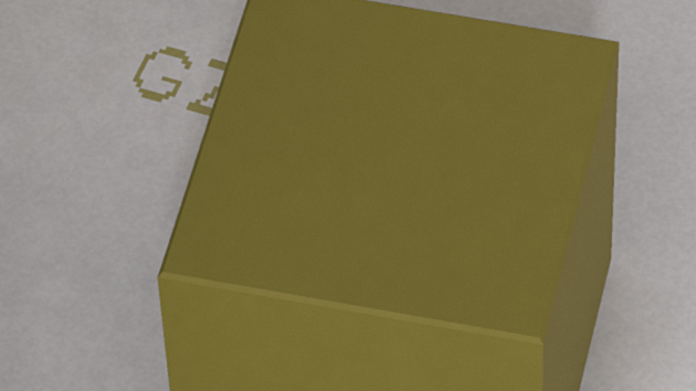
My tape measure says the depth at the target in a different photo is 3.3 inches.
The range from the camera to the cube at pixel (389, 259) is 18.4 inches.
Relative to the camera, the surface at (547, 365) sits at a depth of 18.4 inches.
